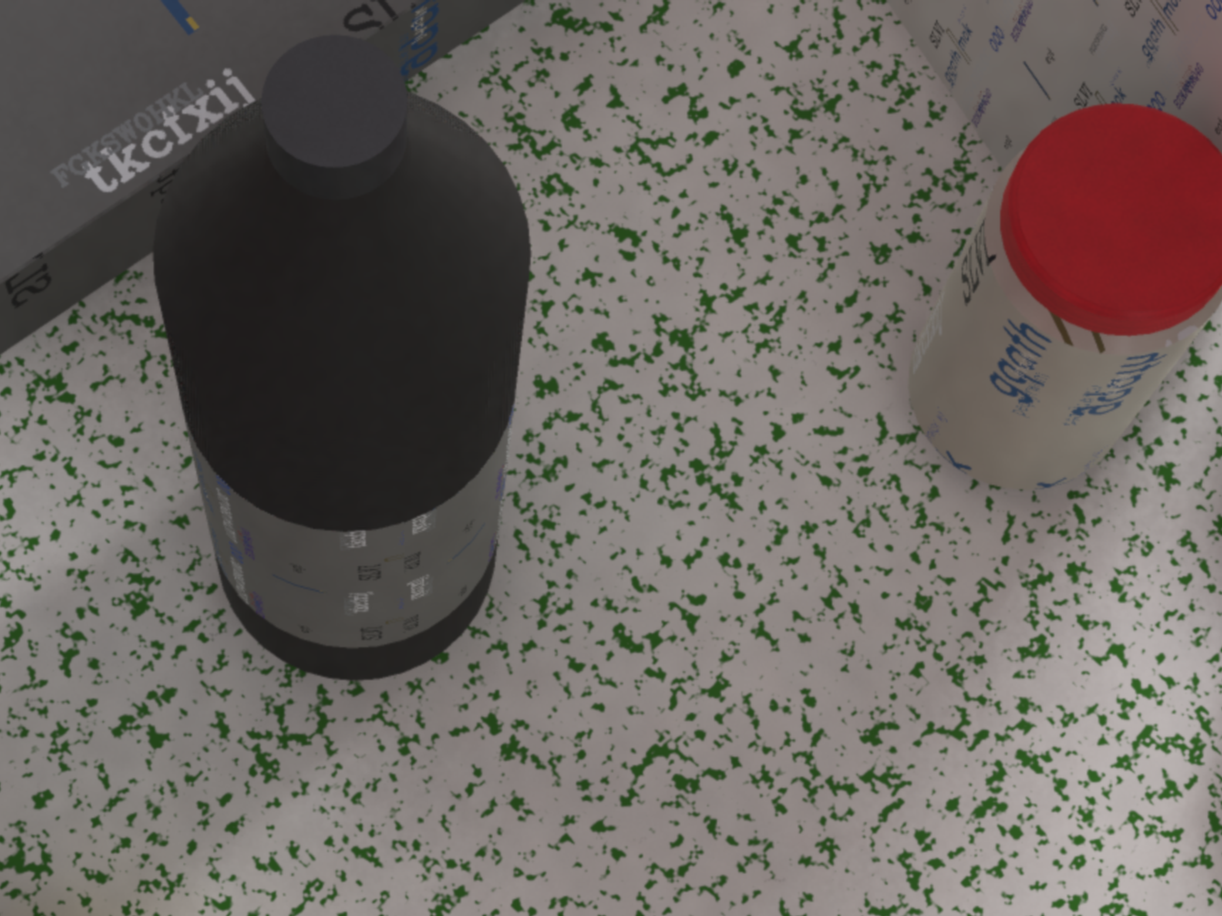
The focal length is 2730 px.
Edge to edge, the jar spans 6.8 centimetres.
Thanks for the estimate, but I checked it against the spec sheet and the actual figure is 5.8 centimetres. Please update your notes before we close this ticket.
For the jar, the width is 5.8 centimetres.
